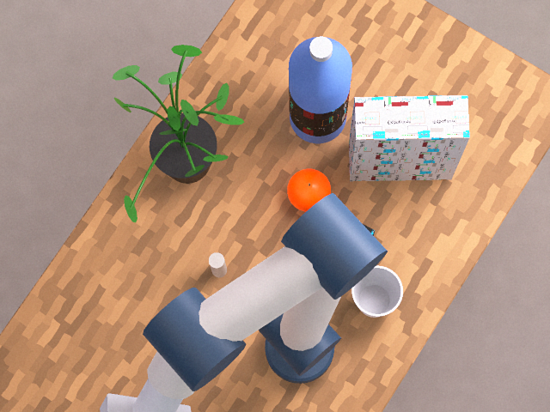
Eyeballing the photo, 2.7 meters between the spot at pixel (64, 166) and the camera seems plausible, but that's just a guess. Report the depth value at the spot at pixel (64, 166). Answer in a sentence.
I'd say 3.05 meters.

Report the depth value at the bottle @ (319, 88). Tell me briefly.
Somewhere near 1.88 meters.

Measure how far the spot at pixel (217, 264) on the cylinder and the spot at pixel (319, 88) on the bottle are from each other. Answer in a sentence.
They're about 0.31 meters apart.

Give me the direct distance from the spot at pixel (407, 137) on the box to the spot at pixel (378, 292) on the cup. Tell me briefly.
Straight line: 0.29 meters.

